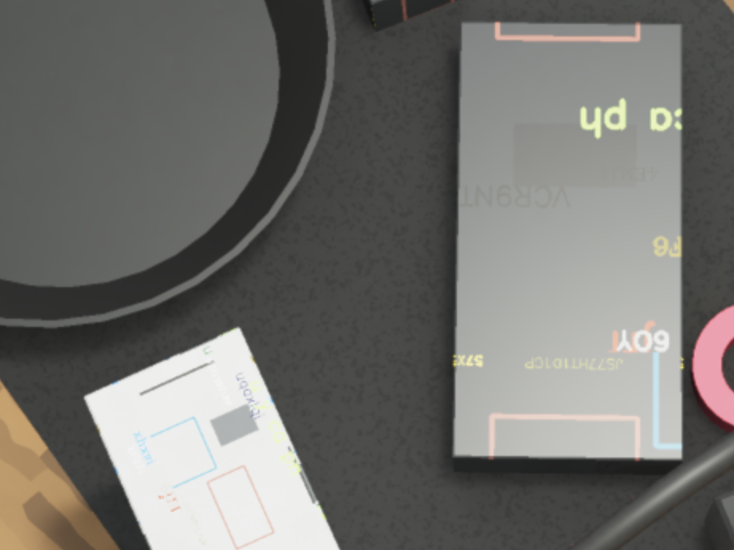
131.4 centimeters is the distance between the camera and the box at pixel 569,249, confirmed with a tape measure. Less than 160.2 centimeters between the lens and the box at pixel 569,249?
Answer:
Yes.
